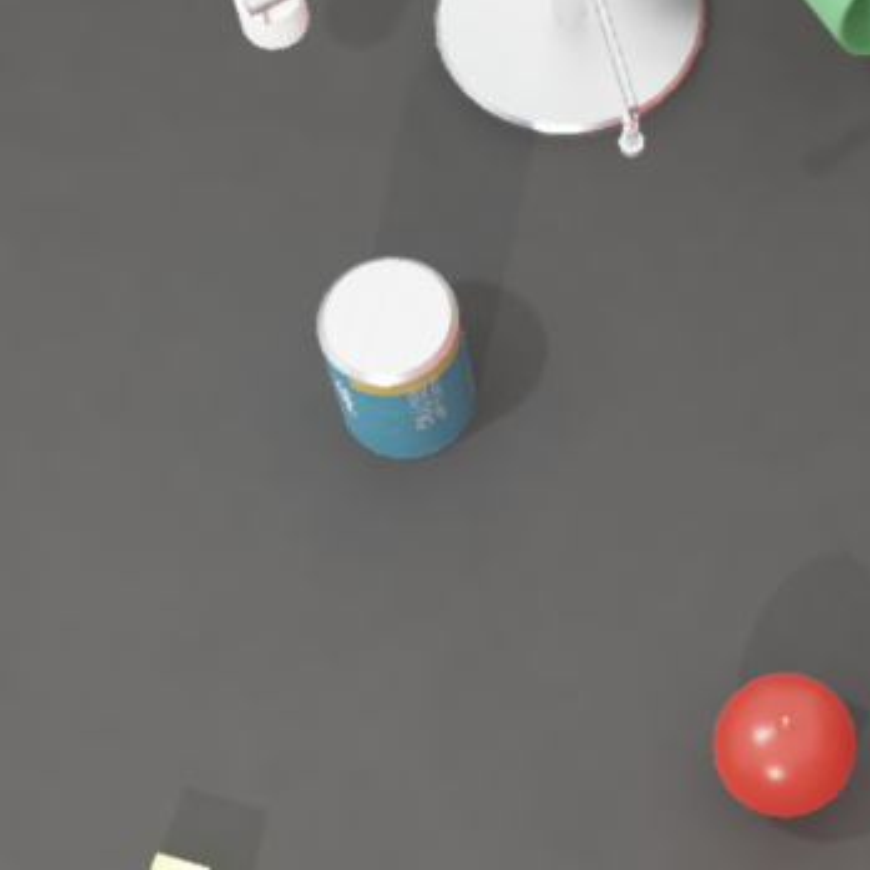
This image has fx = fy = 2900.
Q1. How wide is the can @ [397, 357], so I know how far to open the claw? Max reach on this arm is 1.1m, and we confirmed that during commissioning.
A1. 0.07m.

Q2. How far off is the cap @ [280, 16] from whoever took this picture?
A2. 1.54m.

